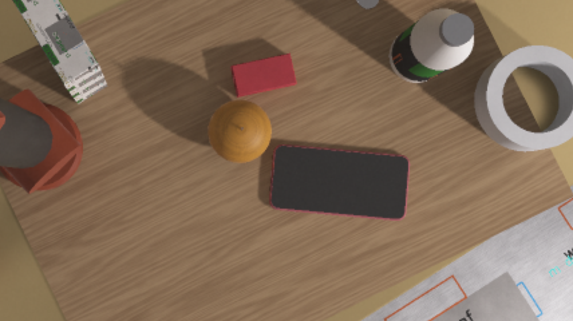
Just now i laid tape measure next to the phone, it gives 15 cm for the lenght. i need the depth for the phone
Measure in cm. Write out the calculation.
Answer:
Physical span ≈ 15.0 cm (your figure)
Endpoints: (270, 176), (408, 188)
Span in the image = √((408 − 270)² + (188 − 176)²) = 139 px
Focal length ≈ 1160 px
Depth = focal length × physical span ÷ span in the image = 1160 × 15.0 ÷ 139 = 125.2 cm
